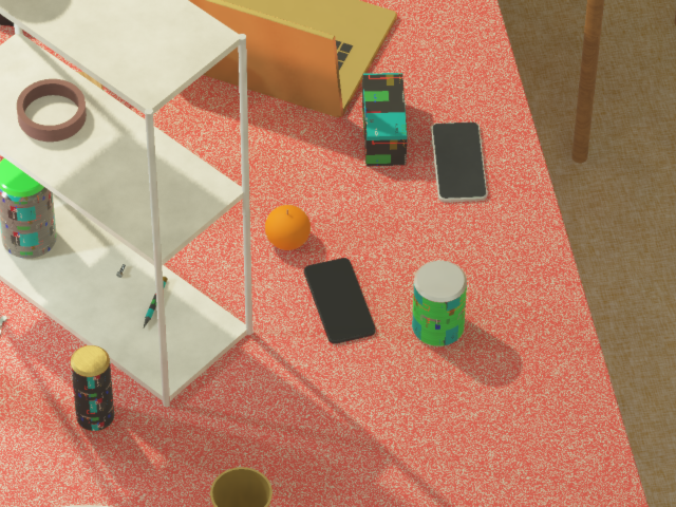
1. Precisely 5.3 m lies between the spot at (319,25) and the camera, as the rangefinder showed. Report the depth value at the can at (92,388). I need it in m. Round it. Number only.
4.7
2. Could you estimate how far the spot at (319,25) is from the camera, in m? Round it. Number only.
5.3
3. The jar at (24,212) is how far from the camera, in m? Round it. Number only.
4.9
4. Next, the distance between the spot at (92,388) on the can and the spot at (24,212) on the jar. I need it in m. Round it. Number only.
0.3
